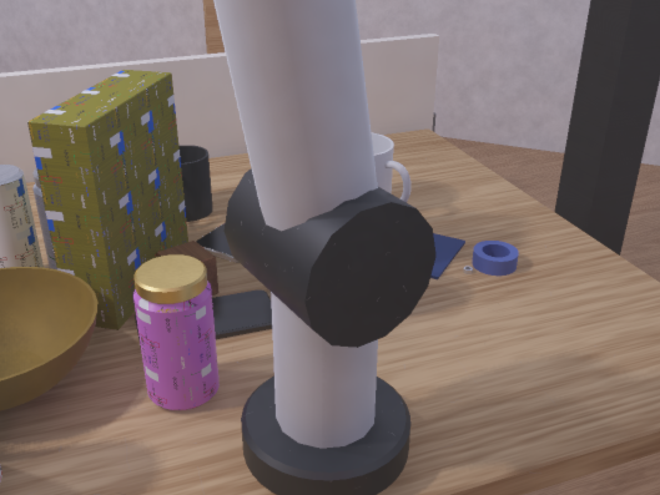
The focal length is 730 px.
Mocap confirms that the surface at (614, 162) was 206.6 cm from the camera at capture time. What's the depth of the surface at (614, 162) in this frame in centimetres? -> 206.6 cm.
